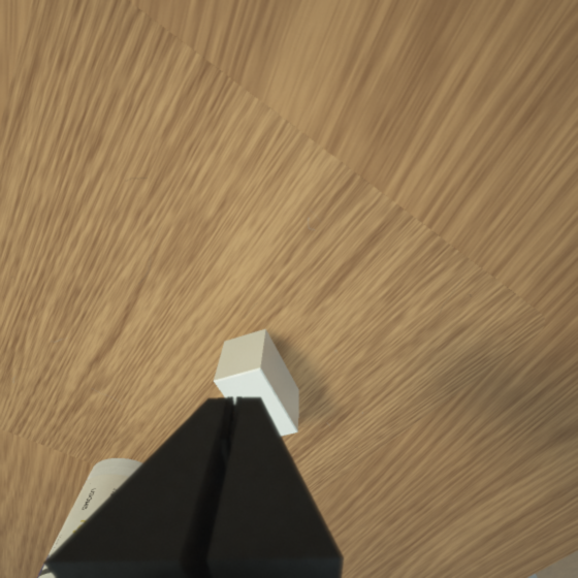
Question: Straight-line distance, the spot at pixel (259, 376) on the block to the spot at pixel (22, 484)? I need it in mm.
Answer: 309mm

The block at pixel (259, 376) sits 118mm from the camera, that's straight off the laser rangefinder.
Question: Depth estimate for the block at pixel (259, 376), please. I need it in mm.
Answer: 118mm

